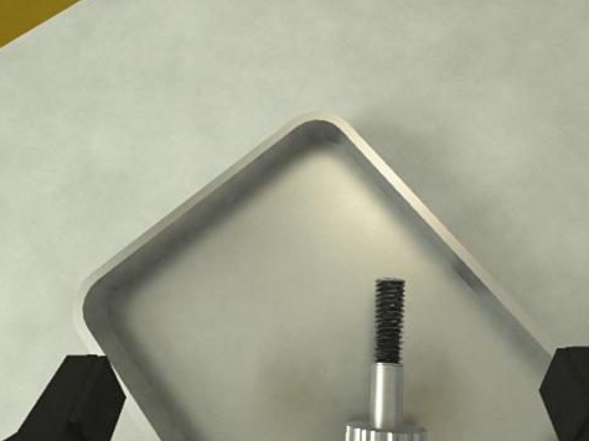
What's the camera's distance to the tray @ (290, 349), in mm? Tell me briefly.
256 millimeters or so.
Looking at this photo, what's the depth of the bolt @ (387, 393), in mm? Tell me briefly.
Somewhere near 219 millimeters.
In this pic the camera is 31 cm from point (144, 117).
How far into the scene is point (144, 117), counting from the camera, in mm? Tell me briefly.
The depth is 310 millimeters.
